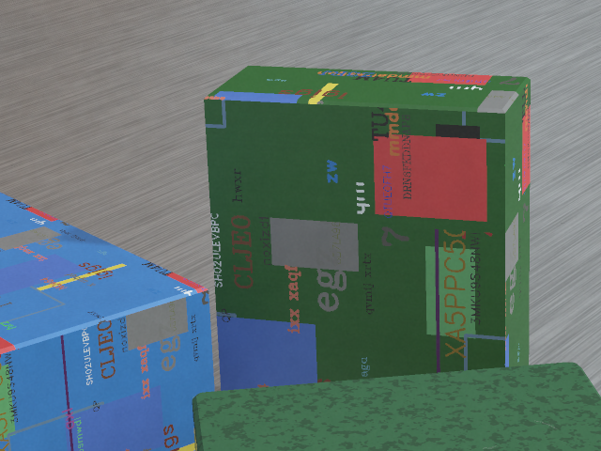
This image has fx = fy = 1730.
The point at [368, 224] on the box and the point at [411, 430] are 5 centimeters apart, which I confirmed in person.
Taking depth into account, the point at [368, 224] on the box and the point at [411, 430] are 5 centimeters apart.
